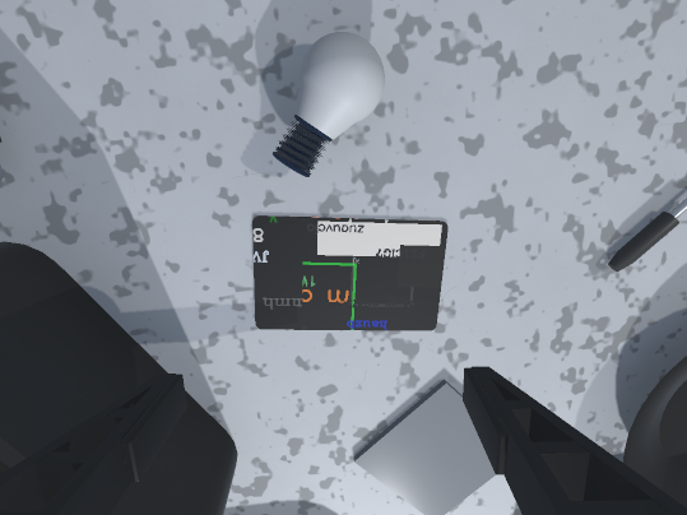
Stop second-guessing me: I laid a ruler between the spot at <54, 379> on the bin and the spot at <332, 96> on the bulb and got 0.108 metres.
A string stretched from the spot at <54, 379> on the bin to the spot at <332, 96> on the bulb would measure 0.108 metres.
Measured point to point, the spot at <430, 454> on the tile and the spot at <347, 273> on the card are 0.087 metres apart.
